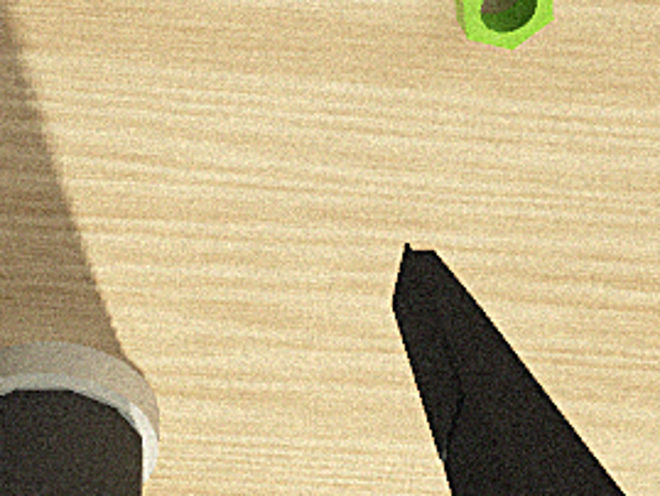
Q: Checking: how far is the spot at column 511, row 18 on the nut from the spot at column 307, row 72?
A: About 65 mm.
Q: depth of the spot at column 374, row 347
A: About 383 mm.
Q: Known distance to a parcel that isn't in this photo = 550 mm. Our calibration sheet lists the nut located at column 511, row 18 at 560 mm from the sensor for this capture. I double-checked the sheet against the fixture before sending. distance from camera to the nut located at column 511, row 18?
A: 560 mm.
